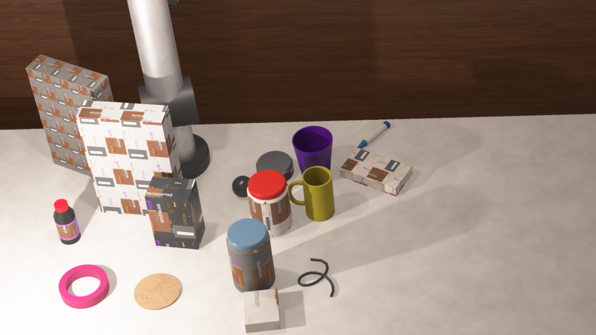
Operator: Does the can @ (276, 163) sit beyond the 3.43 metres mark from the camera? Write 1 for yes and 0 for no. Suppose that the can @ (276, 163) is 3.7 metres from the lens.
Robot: 1
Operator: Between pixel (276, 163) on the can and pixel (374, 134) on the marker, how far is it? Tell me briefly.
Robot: Straight line: 0.31 metres.
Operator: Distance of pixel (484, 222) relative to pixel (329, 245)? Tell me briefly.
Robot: I get 0.42 metres.
